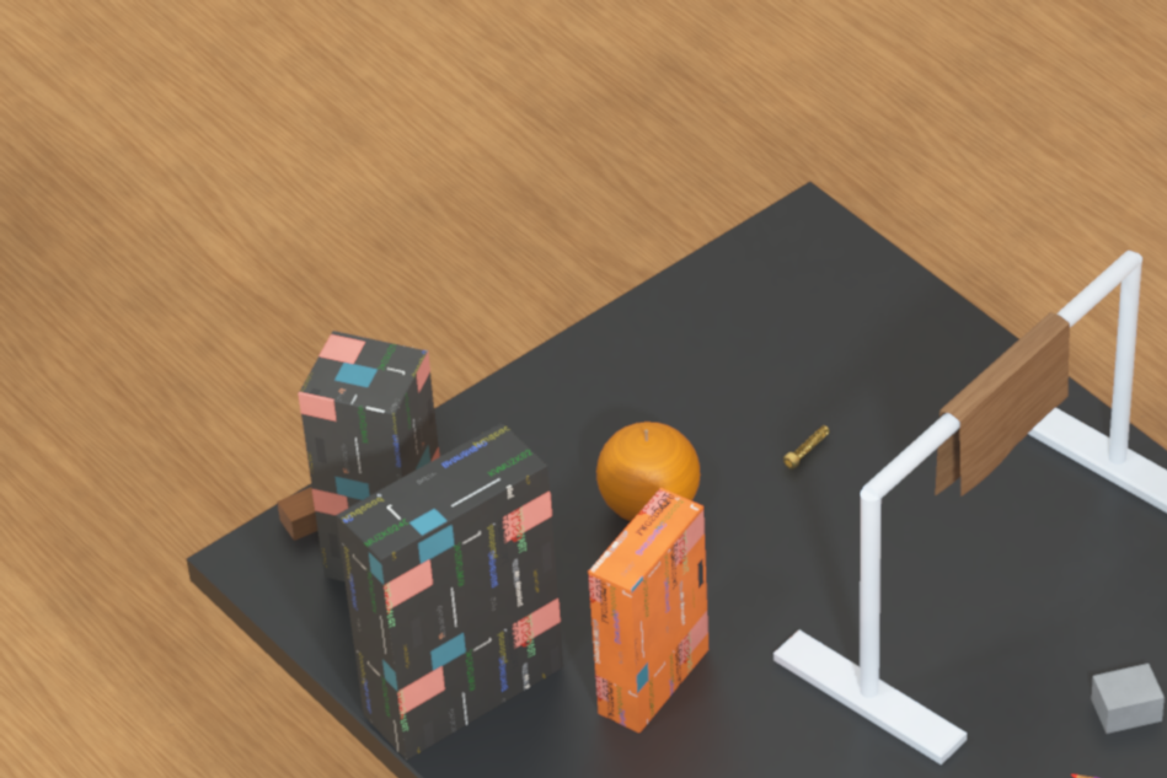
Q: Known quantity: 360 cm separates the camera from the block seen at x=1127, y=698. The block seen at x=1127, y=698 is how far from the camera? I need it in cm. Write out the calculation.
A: Depth = 360.0 cm, as given
No estimate is needed, so the answer is 360.0 cm.
